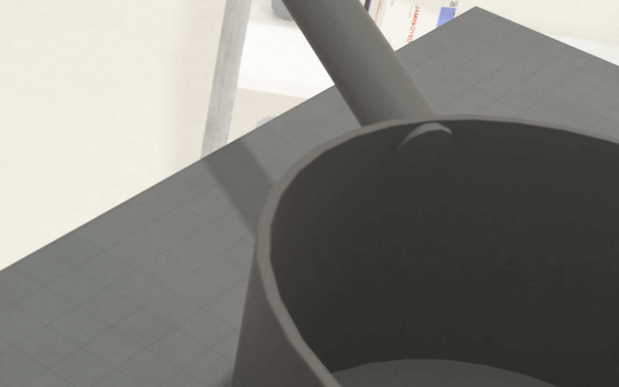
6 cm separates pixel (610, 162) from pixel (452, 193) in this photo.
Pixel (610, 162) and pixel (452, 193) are 6 cm apart.
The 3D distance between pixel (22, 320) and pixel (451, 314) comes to 17.3 cm.
